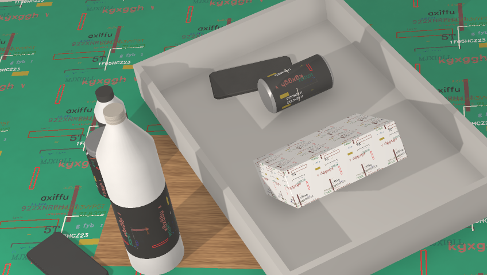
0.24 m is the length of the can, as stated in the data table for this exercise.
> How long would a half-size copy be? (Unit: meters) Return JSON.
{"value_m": 0.12}
